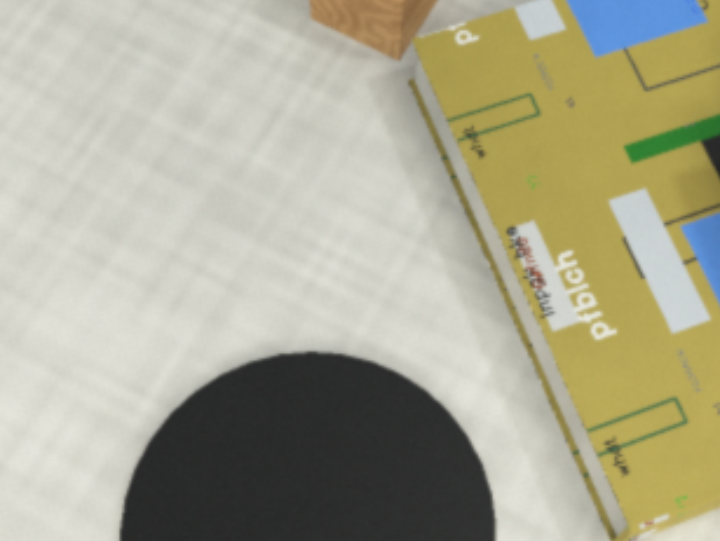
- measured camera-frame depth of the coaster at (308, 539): 34.9 cm
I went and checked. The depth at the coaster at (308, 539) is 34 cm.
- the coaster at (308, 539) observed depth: 34 cm
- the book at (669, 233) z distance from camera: 35.3 cm
